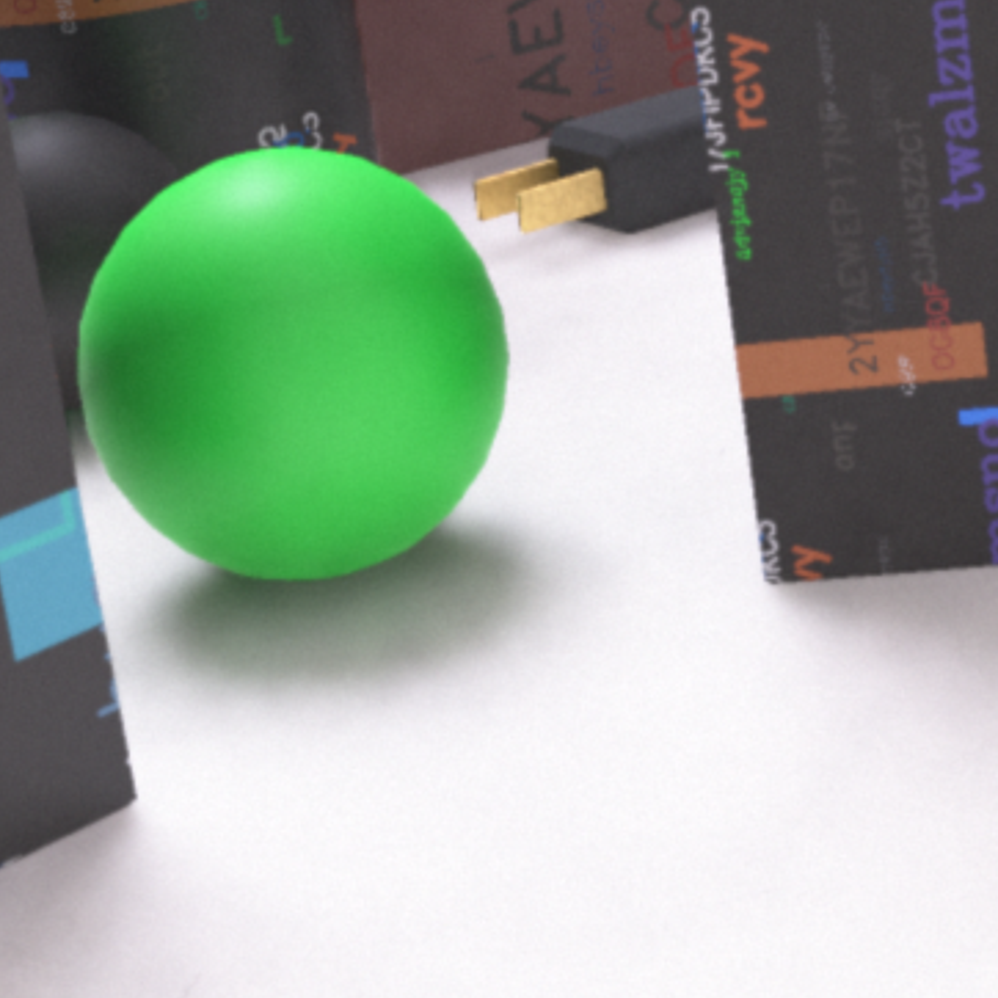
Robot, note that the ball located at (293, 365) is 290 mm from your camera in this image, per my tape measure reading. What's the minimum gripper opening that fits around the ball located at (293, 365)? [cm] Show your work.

Depth = 29.0 cm (from the question)
Endpoints: (78, 363), (508, 363)
Apparent span = 508 - 78 = 430 px
Focal length ≈ 3480 px
Physical span = depth · apparent span / focal length = 29.0 · 430 / 3480 = 3.6 cm
